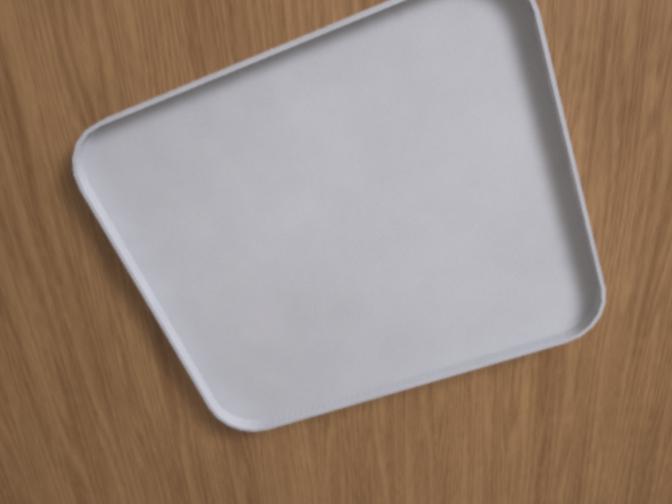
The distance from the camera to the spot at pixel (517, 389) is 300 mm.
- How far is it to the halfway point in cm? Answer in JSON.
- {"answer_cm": 15}
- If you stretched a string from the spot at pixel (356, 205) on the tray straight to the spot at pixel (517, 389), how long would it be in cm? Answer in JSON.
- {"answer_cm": 12.1}
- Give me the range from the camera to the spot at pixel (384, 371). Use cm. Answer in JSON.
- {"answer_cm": 29.7}
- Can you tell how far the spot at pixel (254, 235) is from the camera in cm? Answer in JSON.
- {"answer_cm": 27.1}
